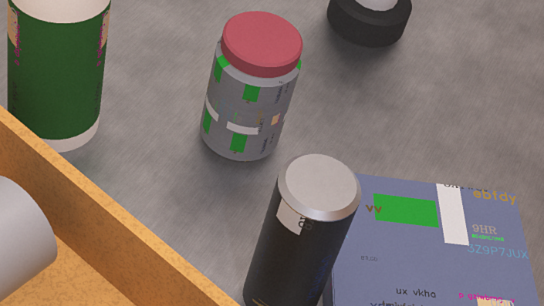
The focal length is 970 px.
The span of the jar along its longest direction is 0.119 meters.
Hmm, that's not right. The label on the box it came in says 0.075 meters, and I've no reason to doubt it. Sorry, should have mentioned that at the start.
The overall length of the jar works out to 0.075 meters.
